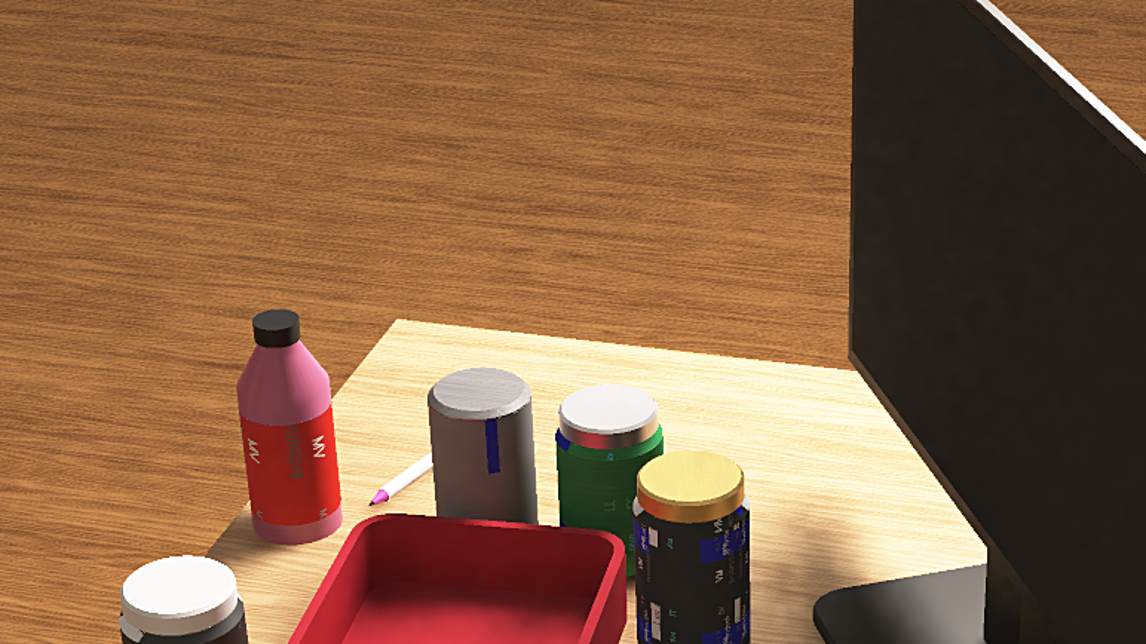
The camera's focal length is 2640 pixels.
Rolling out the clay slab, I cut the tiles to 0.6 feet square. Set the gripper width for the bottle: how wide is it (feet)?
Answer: 0.2
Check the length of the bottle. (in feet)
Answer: 0.5
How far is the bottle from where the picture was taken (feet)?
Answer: 5.6
